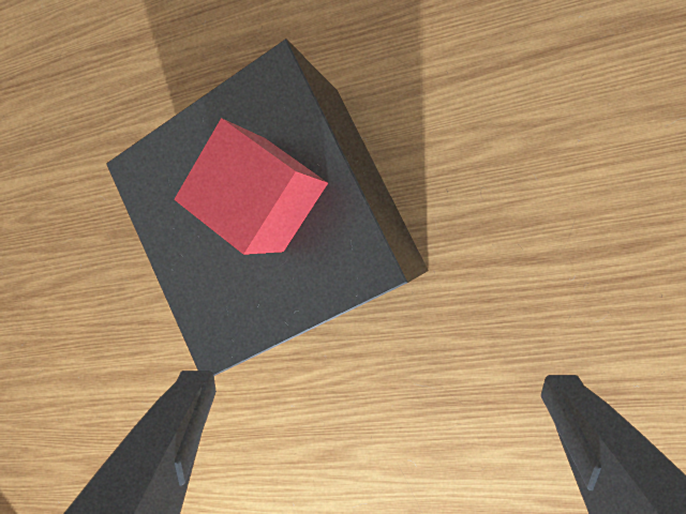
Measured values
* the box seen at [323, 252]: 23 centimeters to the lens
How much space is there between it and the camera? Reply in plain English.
From what you told me, 23 centimeters.
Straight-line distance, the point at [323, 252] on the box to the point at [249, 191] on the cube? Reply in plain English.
I get 5.2 centimeters.
